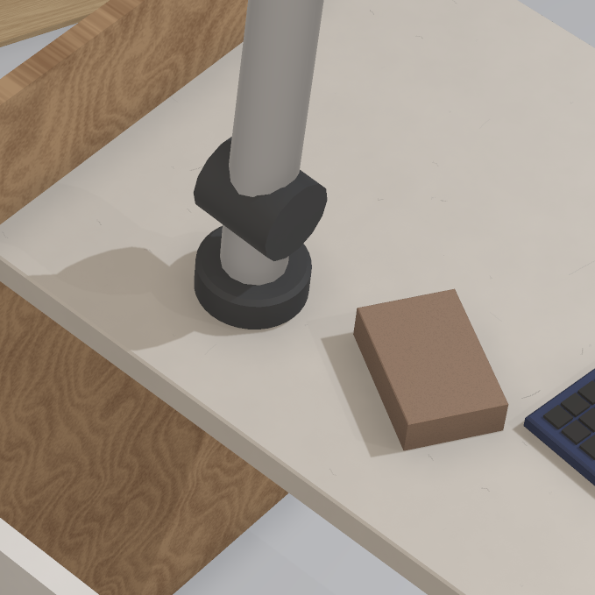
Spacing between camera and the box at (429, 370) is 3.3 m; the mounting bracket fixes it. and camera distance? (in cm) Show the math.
Depth ≈ 330.0 cm (given)
There's nothing to calculate: the depth is 330.0 cm.
